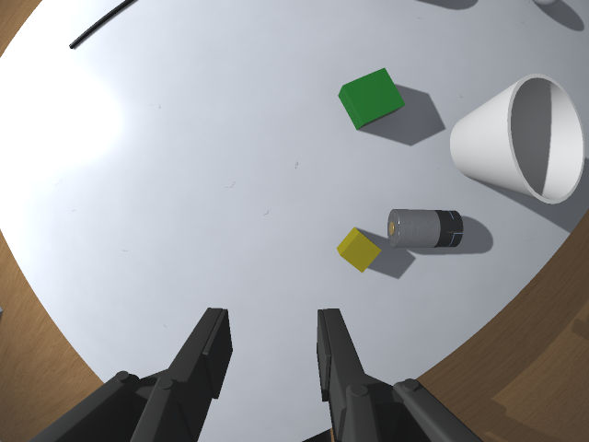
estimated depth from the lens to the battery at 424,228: 0.22 m
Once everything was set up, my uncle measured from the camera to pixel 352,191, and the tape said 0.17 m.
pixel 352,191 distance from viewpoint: 0.17 m
